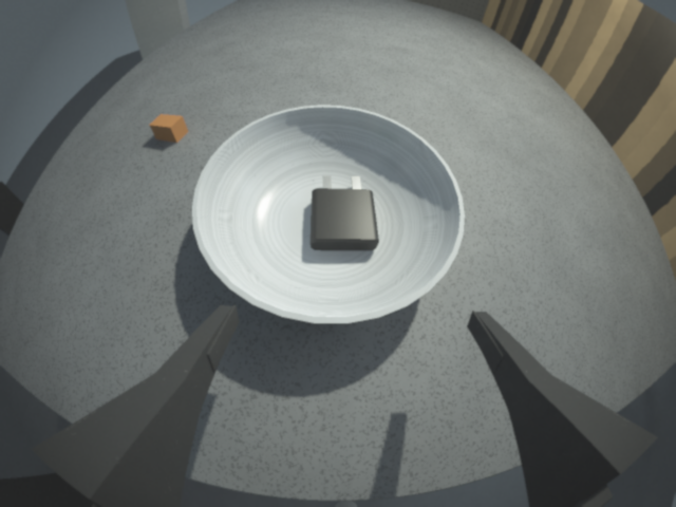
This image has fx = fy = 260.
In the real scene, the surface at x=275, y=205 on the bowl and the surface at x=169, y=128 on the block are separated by 16 centimeters, point to point.
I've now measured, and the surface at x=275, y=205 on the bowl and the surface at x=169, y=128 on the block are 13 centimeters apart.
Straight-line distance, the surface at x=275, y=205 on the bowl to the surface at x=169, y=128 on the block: 13 centimeters.
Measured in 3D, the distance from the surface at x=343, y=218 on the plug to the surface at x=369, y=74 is 23 centimeters.
